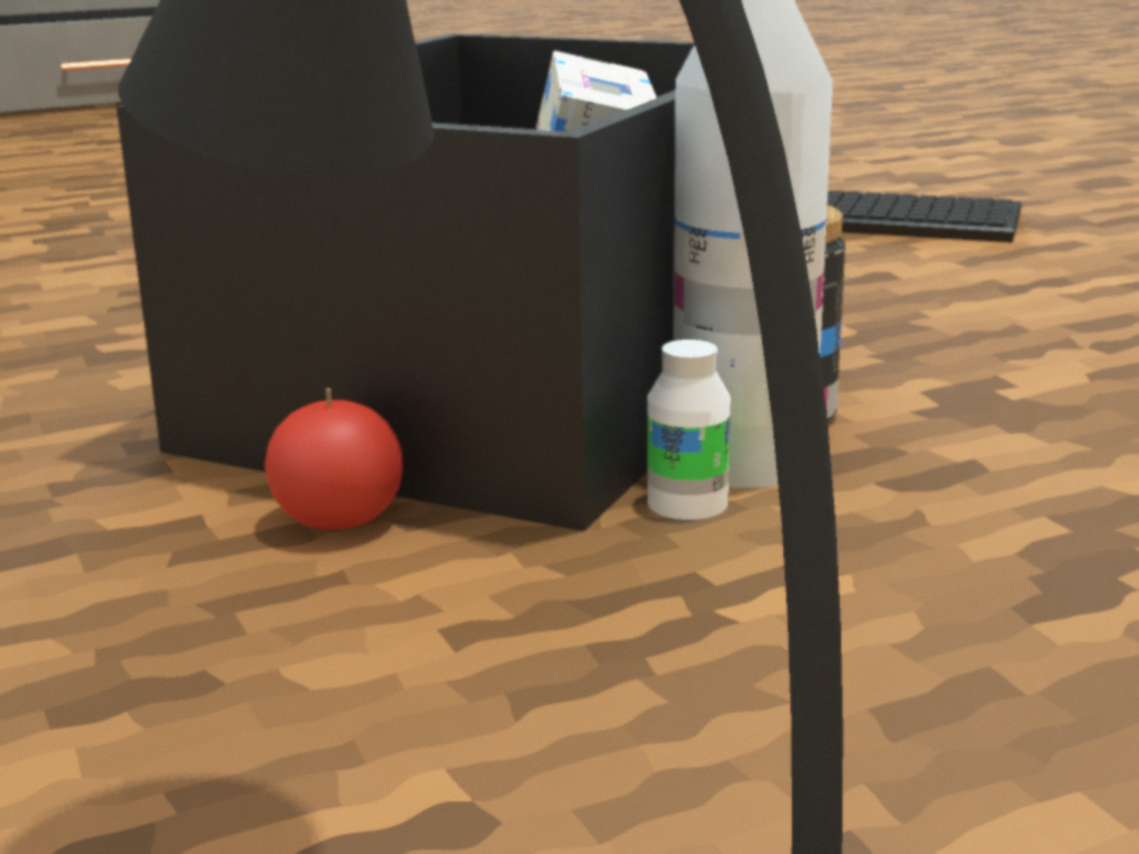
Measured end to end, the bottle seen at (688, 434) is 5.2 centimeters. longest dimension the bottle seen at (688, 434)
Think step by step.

Actual size ≈ 5.2 cm (your figure)
So the length is 5.2 cm.
